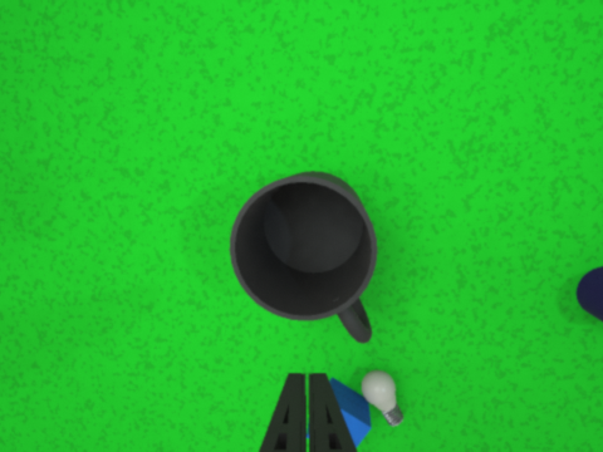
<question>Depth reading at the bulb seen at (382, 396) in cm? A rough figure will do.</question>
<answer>29 centimeters.</answer>
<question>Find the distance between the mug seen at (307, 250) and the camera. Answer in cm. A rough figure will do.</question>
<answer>29 centimeters.</answer>
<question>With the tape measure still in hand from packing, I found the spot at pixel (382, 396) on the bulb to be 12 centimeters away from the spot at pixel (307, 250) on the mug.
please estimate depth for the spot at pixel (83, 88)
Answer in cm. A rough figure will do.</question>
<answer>30 centimeters.</answer>
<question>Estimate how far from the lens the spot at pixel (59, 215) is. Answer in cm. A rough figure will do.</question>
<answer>32 centimeters.</answer>
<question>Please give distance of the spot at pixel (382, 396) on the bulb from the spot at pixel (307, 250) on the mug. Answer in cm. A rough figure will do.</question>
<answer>12 centimeters.</answer>
